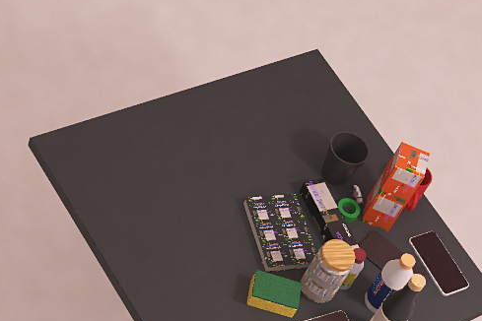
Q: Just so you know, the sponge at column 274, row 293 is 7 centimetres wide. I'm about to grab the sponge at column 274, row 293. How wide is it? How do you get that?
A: Physical size: about 7.0 cm (from the question)
No estimate is needed, so the answer is 7.0 cm.
